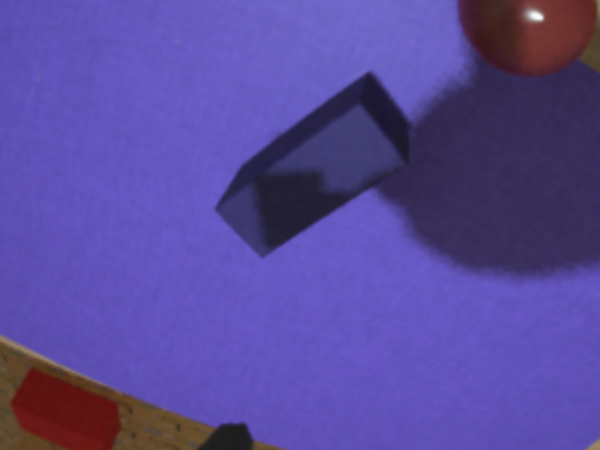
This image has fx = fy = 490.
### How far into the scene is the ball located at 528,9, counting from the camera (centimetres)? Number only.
14.2

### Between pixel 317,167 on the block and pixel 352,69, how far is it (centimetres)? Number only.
5.7

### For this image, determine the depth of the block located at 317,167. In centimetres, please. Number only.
20.1

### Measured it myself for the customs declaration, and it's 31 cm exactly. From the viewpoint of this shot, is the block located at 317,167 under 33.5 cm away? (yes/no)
yes

